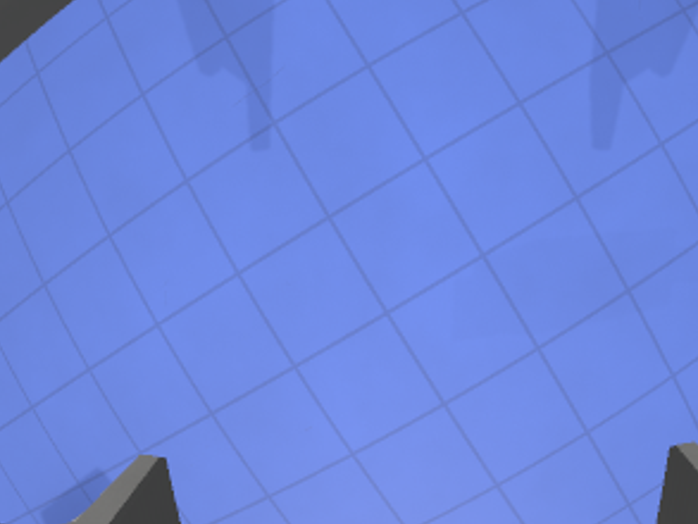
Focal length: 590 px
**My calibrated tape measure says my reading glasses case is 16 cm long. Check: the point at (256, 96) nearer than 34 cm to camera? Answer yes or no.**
Yes.

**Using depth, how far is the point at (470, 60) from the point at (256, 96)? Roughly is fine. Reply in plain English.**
Around 8 cm.

